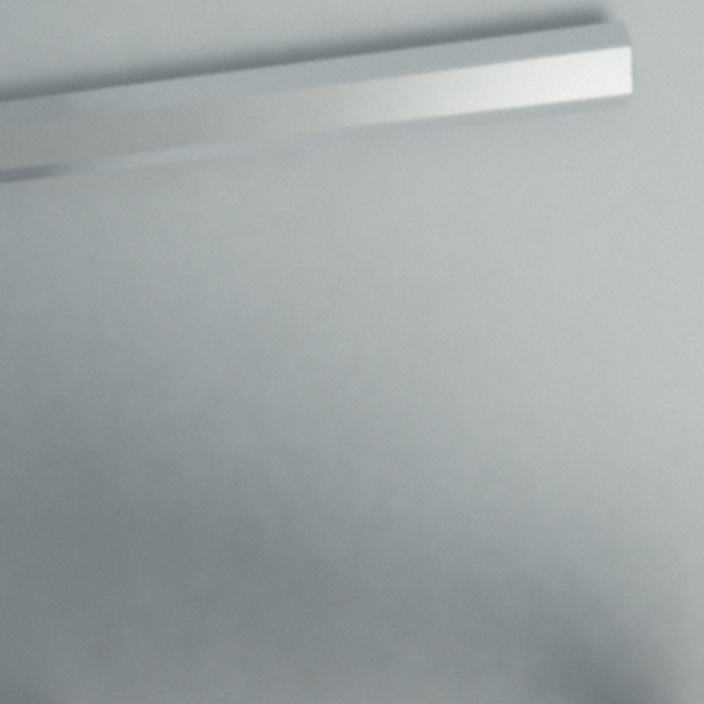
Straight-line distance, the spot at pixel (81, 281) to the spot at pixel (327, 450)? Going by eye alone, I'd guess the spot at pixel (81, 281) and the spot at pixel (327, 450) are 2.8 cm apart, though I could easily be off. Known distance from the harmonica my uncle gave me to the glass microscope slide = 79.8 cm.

3.2 cm

